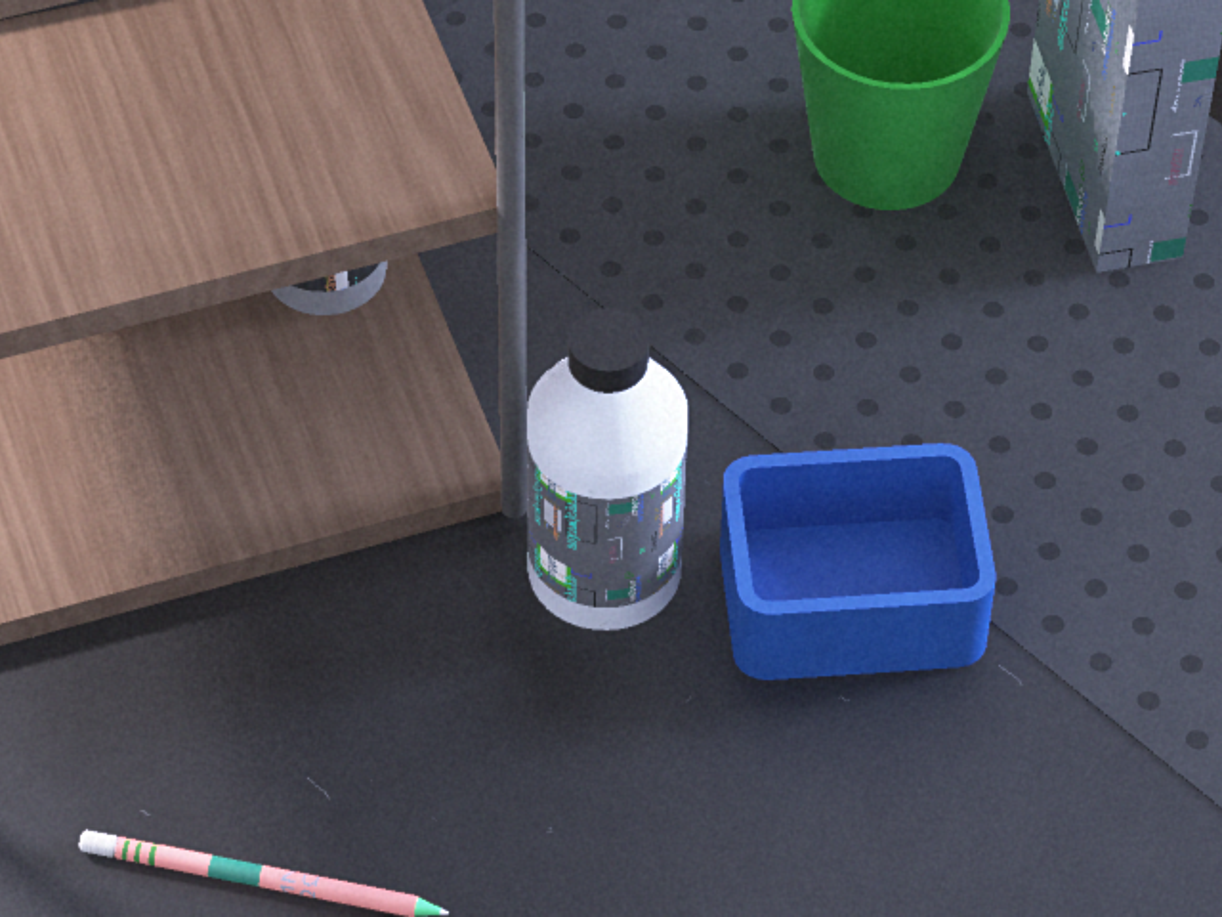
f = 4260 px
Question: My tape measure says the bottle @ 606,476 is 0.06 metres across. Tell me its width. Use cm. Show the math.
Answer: Real size ≈ 6.0 cm (your figure)
So the width is 6.0 cm.
